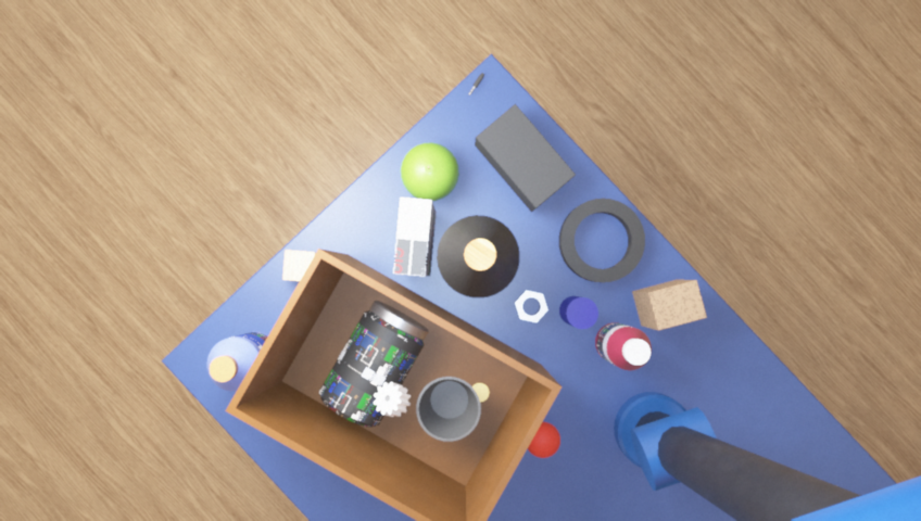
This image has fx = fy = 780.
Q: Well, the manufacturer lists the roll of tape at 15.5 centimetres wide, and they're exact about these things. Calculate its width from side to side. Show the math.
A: True size = 15.5 cm, as given
There's nothing to calculate: the width is 15.5 cm.
